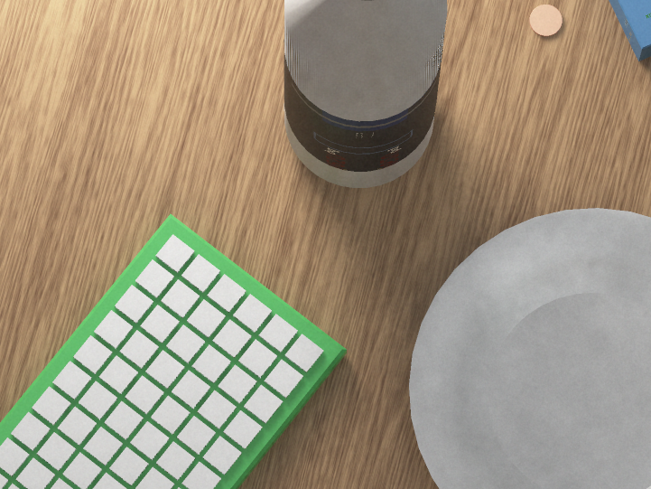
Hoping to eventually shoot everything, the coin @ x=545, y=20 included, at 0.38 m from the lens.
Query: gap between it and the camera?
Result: Roughly 2.83 m.
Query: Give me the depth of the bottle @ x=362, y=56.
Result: Roughly 2.57 m.
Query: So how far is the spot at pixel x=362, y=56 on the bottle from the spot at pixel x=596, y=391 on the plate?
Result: Roughly 0.31 m.
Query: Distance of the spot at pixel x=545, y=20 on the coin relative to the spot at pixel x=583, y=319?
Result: Roughly 0.18 m.
